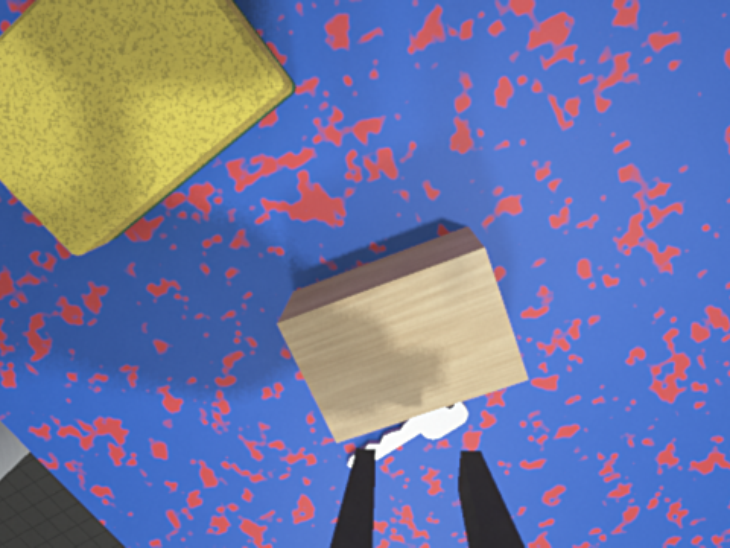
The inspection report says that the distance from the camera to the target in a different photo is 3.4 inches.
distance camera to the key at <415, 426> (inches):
7.6
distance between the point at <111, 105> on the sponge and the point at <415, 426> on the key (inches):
6
